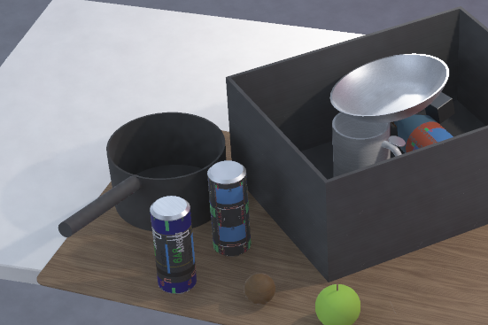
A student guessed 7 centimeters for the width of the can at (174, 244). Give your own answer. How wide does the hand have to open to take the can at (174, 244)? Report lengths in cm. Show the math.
Depth ≈ 225.1 cm
Endpoints: (154, 246), (192, 243)
Size in the image = √((192 - 154)² + (246 - 243)²) = 38 px
Focal length ≈ 1680 px
Physical size = depth × size in the image / focal length = 225.1 × 38 / 1680 = 5.1 cm
